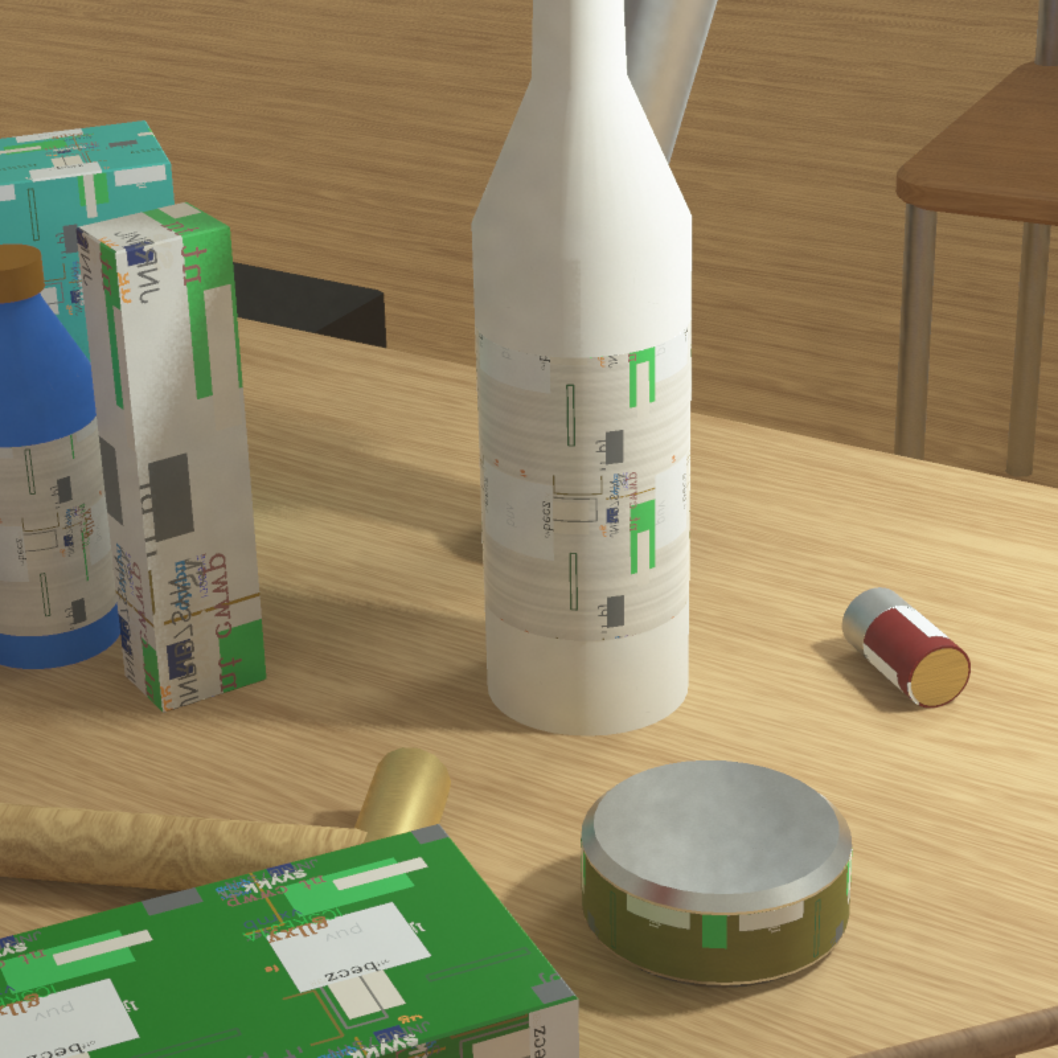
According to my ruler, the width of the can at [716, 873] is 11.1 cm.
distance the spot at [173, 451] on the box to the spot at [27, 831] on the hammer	20.8 cm
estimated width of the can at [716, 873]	11.1 cm
